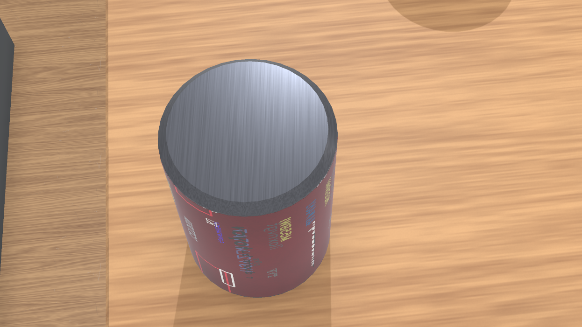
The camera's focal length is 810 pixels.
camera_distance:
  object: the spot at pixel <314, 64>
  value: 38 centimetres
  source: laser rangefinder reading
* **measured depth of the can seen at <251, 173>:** 26 centimetres.
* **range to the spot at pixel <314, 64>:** 38 centimetres.
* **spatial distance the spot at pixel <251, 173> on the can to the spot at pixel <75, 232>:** 79 centimetres.
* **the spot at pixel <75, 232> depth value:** 100 centimetres.
